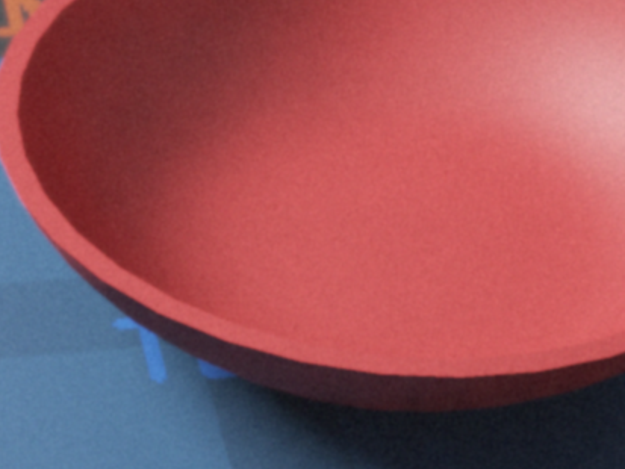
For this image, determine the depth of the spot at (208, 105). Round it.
37 centimeters
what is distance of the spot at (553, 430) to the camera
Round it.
33 centimeters
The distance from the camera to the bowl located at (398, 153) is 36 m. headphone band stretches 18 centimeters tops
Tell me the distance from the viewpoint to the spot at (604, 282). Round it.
34 centimeters
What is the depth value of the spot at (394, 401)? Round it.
30 centimeters
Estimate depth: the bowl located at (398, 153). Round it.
About 36 centimeters, going by the photo. Is 36 m a typo?
